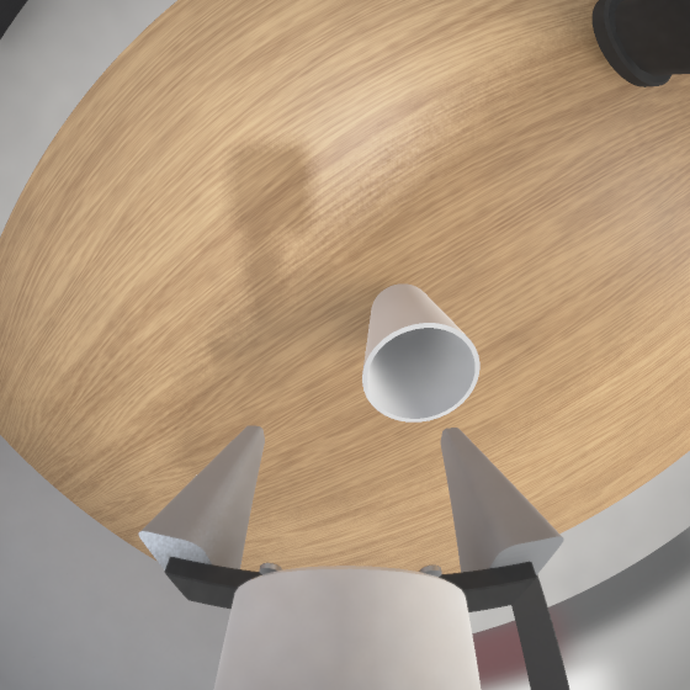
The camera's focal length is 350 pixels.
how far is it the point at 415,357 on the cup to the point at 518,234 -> 0.129 m
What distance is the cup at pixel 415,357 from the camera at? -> 0.264 m
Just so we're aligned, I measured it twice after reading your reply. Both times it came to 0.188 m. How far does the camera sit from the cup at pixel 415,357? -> 0.188 m
